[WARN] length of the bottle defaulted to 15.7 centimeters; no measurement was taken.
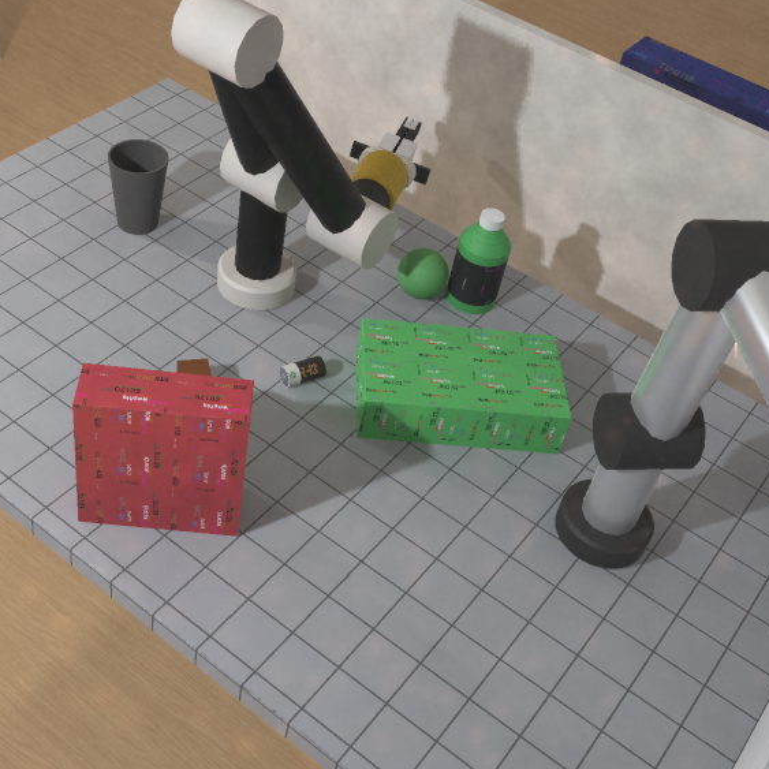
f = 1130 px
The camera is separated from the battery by 133.6 centimeters.
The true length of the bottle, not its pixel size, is 14.3 centimeters.
